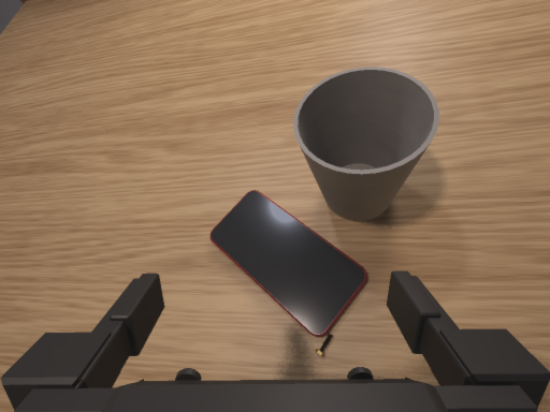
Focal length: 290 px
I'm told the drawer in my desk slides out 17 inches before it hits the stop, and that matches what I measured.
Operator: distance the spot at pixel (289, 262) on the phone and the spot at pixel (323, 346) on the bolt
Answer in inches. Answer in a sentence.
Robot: From the spot at pixel (289, 262) on the phone to the spot at pixel (323, 346) on the bolt it is 2.8 inches.
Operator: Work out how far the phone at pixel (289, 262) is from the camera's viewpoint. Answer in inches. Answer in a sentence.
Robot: Relative to the camera, the phone at pixel (289, 262) sits at a depth of 10 inches.
